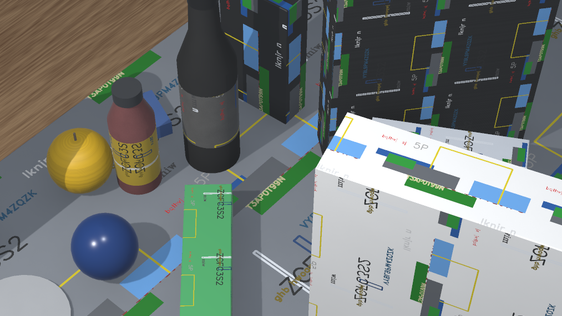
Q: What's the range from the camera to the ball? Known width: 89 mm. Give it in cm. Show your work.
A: Real size = 8.9 cm (given)
Opposite edges: (70, 246), (138, 246)
Apparent size = 138 − 70 = 68 px
Focal length ≈ 1090 px
Depth = focal length × real size / apparent size = 1090 × 8.9 / 68 = 142.7 cm
